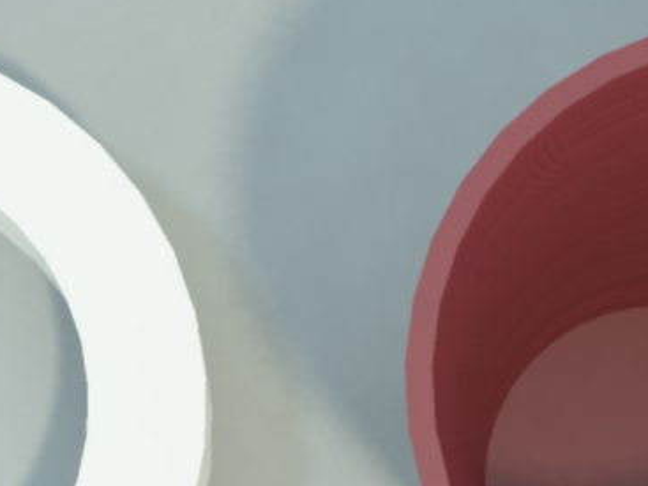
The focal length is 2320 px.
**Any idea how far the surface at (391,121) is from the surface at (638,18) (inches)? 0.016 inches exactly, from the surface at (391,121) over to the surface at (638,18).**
Roughly 1.6 inches. The 0.016 inches figure must have the wrong number or unit.

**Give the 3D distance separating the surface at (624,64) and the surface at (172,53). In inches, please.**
4.4 inches

